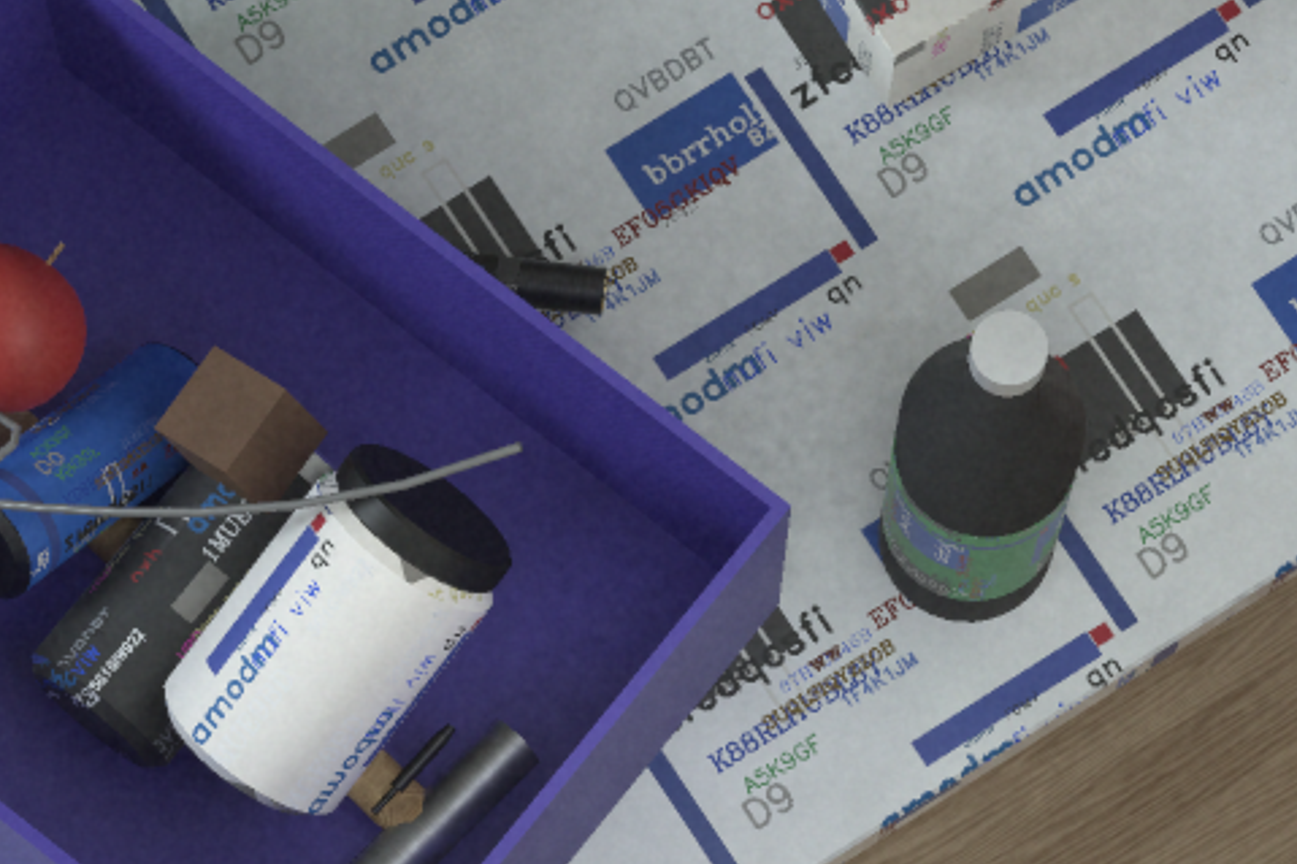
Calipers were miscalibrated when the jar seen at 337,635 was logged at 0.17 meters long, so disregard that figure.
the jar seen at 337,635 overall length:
0.15 meters
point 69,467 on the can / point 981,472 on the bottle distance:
0.39 meters
